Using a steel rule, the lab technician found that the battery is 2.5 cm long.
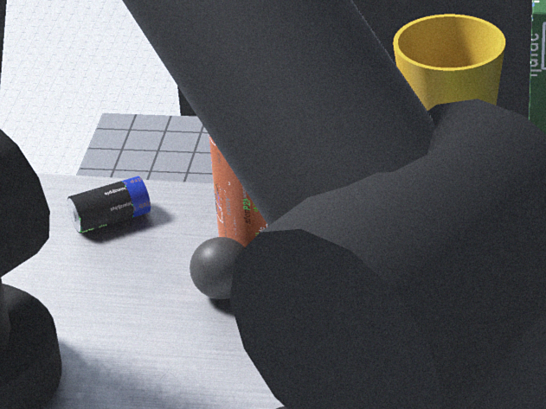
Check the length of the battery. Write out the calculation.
Actual size = 2.5 cm (your figure)
Answer: 2.5 cm
